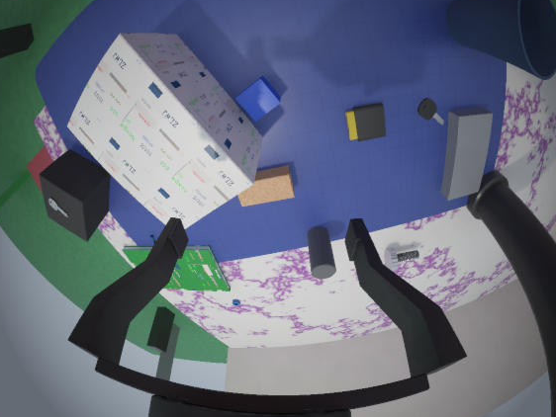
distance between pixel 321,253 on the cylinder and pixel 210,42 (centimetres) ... 26.3
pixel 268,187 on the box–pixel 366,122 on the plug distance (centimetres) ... 12.5
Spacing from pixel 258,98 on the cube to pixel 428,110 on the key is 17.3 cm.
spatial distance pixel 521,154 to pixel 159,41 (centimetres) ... 48.2
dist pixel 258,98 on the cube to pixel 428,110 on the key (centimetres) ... 17.3
